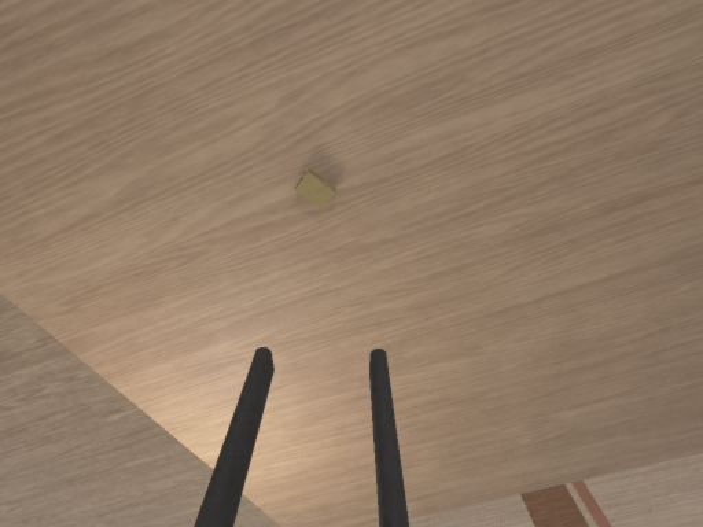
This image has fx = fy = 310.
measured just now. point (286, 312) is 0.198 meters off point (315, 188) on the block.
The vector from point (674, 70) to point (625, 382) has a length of 0.534 meters.
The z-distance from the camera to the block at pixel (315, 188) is 0.352 meters.
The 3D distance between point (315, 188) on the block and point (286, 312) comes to 0.198 meters.
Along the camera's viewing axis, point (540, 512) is 1.392 meters out.
